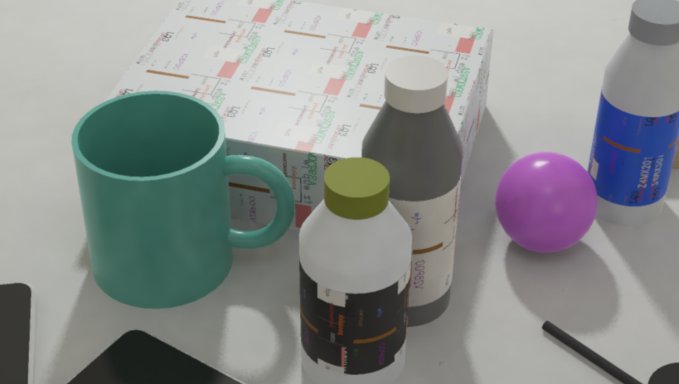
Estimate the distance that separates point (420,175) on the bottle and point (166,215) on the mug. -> 5.2 in
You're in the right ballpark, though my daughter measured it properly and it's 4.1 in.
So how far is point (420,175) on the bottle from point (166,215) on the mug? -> 4.1 in
